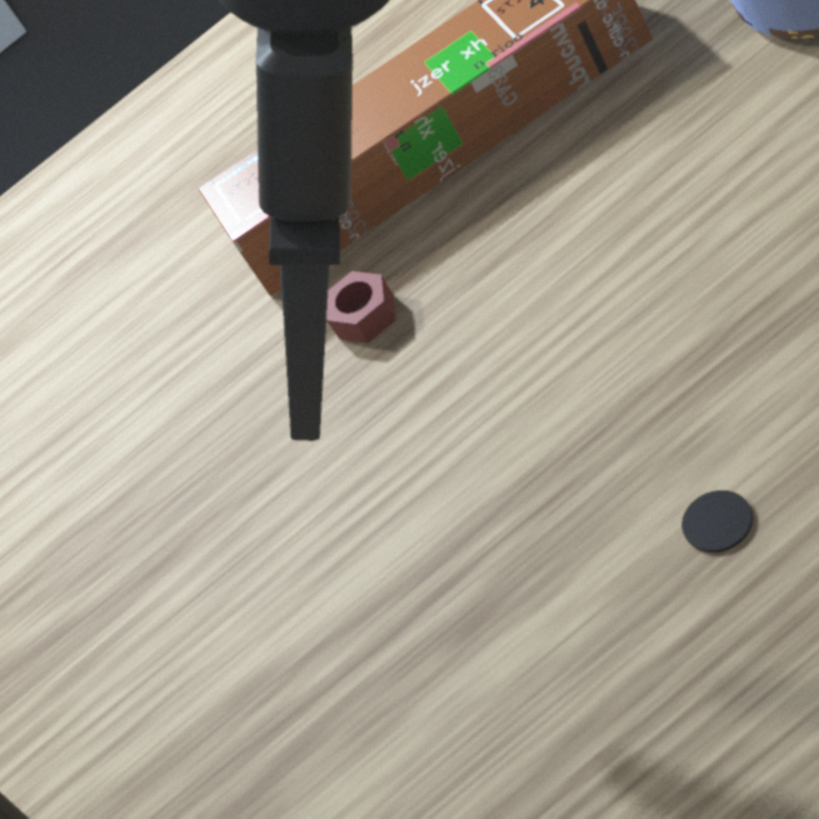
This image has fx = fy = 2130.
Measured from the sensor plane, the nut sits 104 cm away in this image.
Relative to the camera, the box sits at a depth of 107 cm.
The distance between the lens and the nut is 104 cm.
